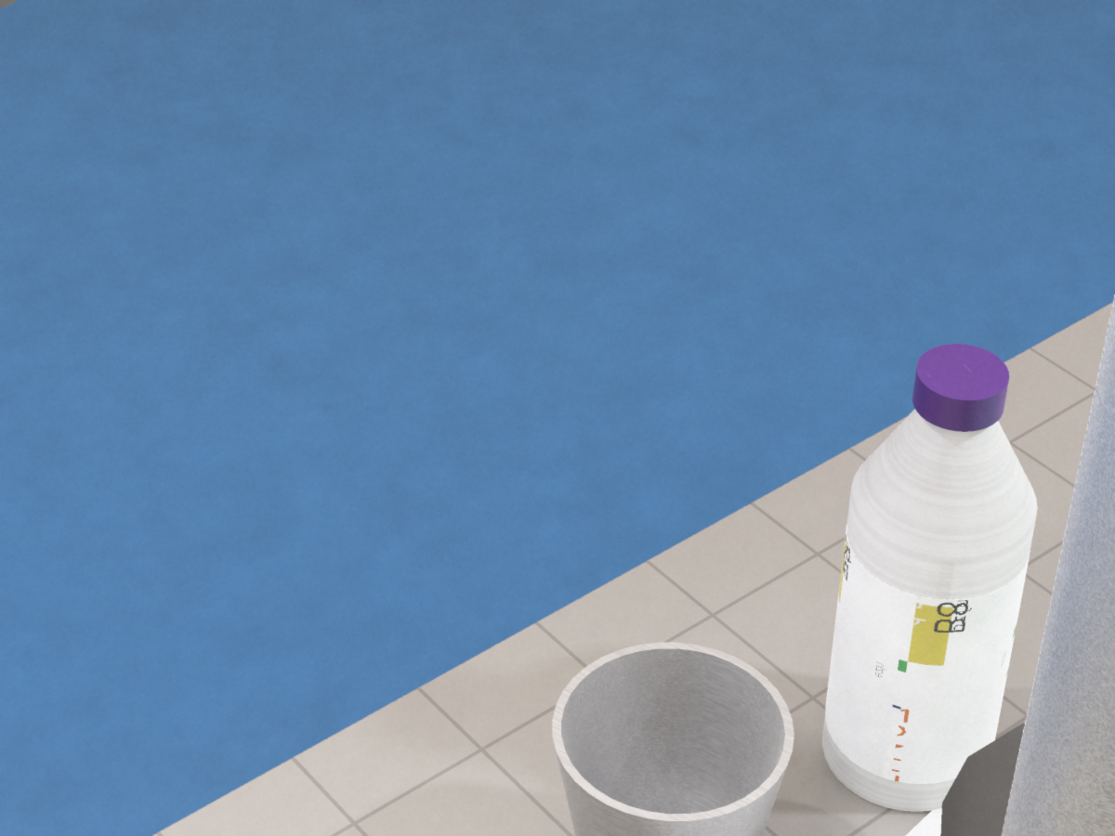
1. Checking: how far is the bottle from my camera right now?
753 mm.
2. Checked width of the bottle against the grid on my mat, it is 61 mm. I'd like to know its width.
61 mm.
